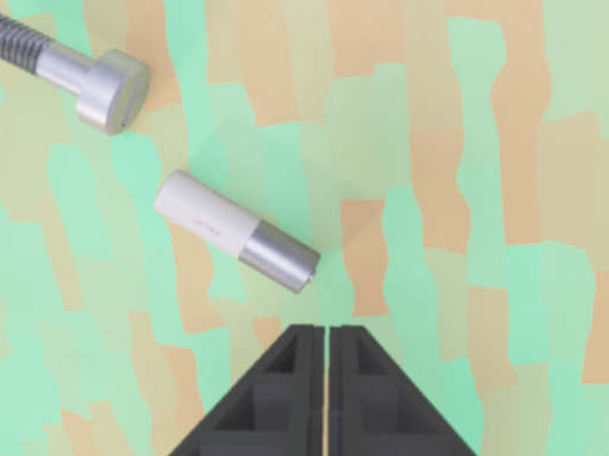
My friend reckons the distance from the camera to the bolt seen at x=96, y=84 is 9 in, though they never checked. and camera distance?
Its depth is about 7 in.

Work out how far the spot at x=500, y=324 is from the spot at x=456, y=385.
Somewhere around 1 in.

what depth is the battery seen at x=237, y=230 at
The depth is 7 in.

